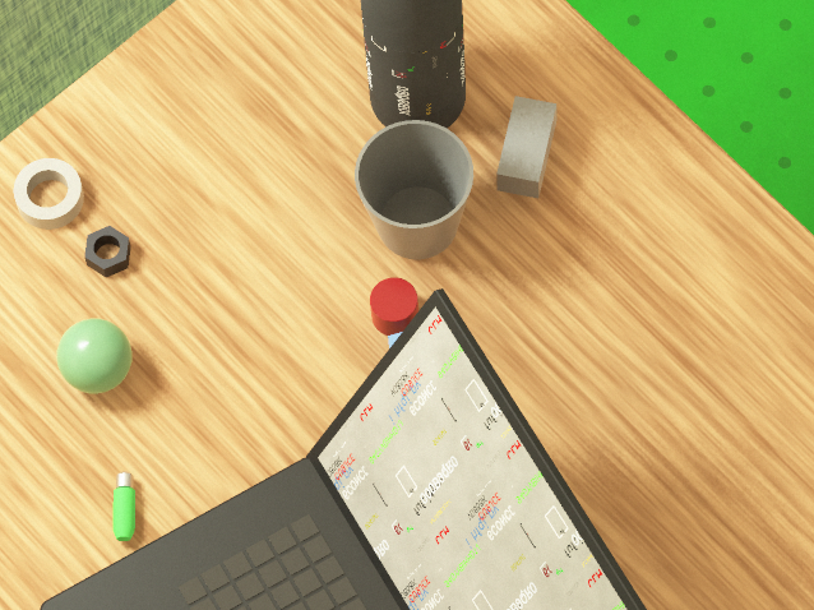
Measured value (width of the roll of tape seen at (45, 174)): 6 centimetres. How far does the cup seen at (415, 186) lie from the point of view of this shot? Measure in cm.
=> approximately 340 centimetres
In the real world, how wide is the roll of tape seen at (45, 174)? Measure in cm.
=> 6 centimetres
